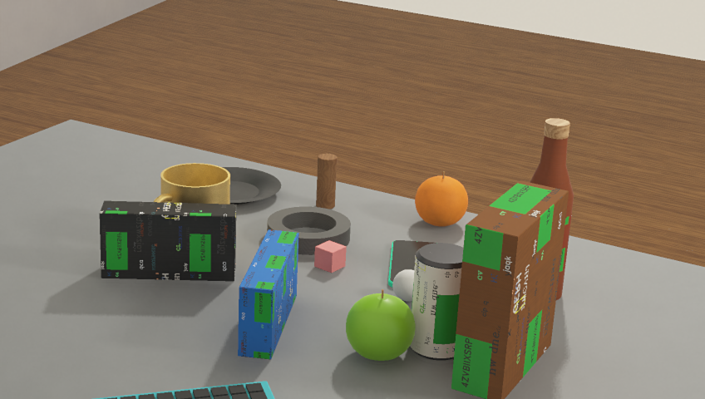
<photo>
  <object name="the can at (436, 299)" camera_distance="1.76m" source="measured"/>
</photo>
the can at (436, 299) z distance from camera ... 1.76m
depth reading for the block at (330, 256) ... 2.05m
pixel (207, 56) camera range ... 6.95m
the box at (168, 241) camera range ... 1.98m
